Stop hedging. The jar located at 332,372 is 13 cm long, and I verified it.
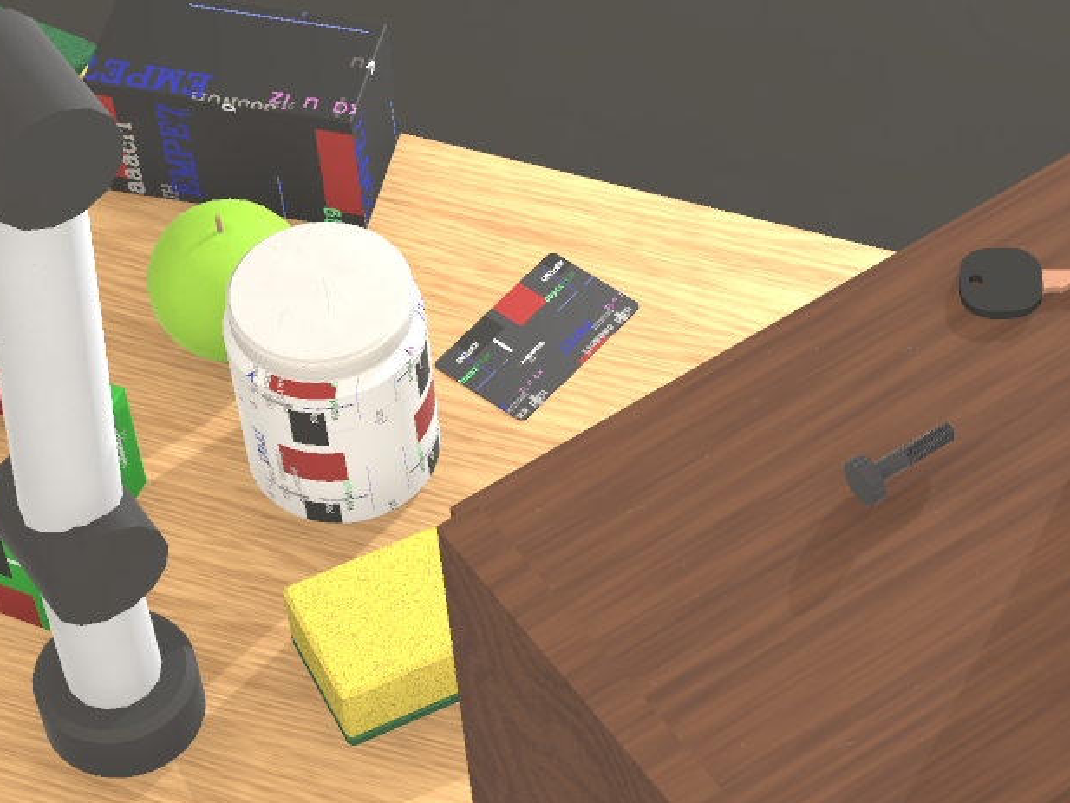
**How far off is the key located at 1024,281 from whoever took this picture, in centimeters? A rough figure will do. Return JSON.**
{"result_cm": 103}

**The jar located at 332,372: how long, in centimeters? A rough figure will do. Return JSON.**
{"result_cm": 13}

